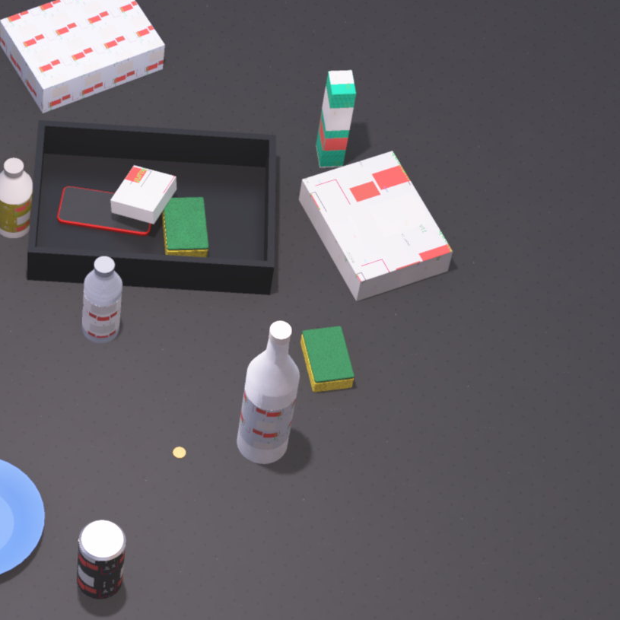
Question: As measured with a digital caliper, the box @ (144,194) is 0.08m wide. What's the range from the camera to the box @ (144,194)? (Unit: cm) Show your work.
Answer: Real size = 8.0 cm (given)
Opposite edges: (119, 187), (168, 201)
Apparent size = √((168 − 119)² + (201 − 187)²) = 51 px
Focal length ≈ 2550 px
Distance = focal length × real size ÷ apparent size = 2550 × 8.0 ÷ 51 = 400.0 cm
